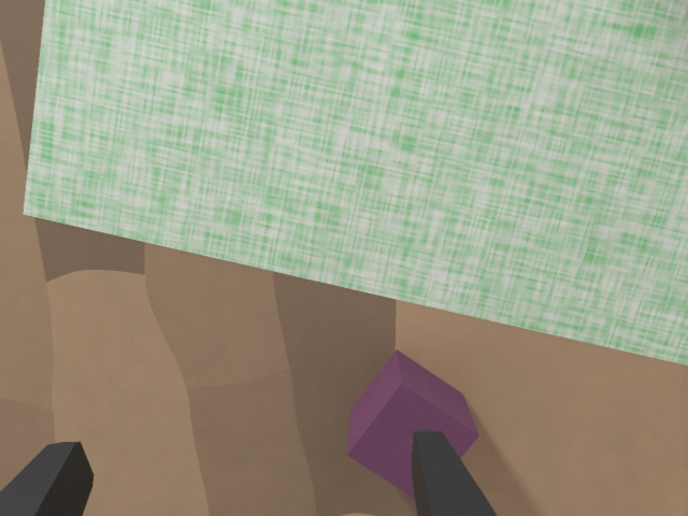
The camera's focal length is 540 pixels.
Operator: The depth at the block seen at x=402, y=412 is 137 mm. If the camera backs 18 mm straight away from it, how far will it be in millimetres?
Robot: That would be 155 mm.
